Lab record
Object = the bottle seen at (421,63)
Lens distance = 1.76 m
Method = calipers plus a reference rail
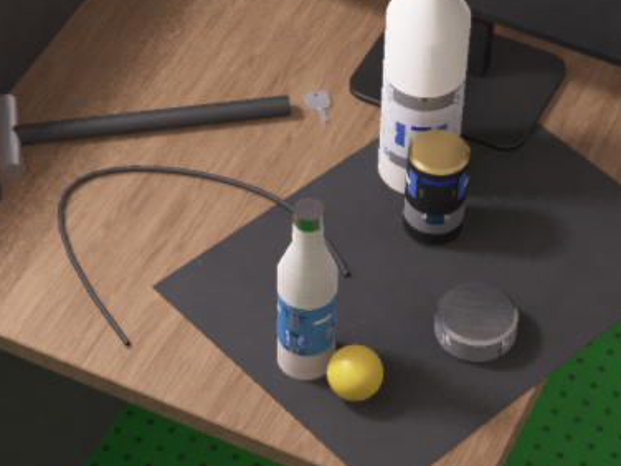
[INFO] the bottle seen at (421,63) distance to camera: 1.76 m
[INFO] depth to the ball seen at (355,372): 1.7 m
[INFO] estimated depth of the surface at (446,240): 1.84 m
